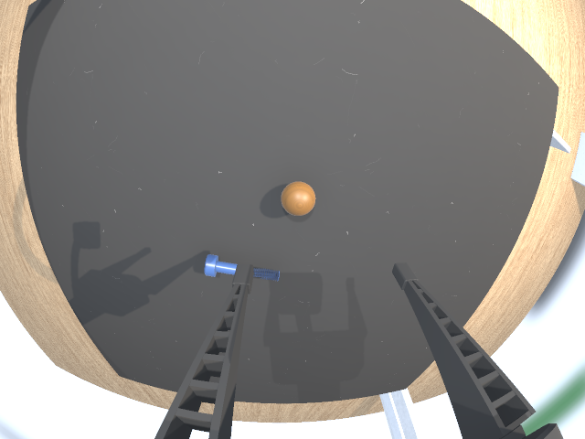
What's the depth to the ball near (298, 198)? 0.252 metres
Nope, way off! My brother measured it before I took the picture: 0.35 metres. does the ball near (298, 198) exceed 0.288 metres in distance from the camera Yes
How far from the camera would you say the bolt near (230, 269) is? 0.43 metres
